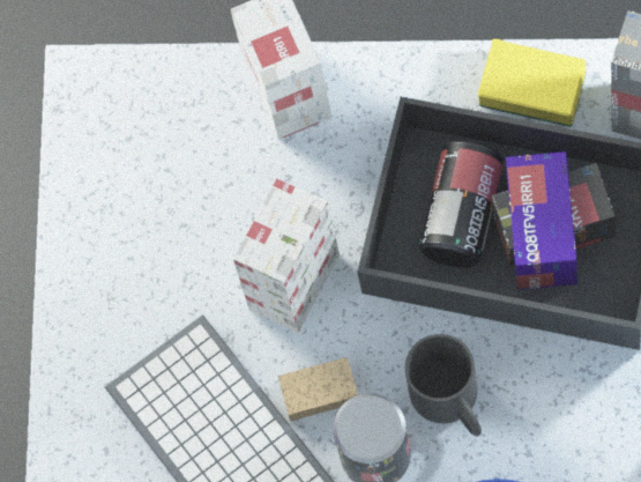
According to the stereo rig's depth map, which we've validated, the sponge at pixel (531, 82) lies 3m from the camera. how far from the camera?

That's 3m.

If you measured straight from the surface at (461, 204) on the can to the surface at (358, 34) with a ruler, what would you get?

Straight line: 0.79m.

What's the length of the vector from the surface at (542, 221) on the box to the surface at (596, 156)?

It comes to 0.09m.

